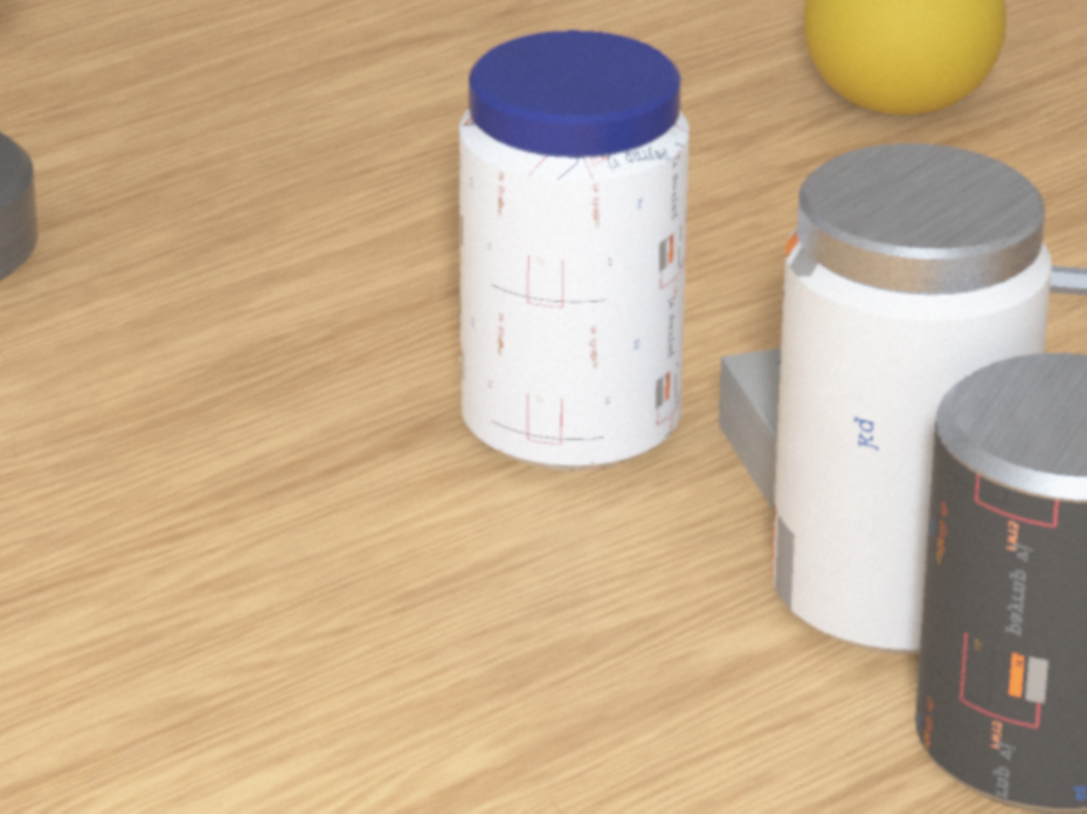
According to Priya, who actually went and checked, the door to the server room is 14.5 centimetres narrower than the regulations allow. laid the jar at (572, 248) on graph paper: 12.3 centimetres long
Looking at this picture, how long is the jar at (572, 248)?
12.3 centimetres
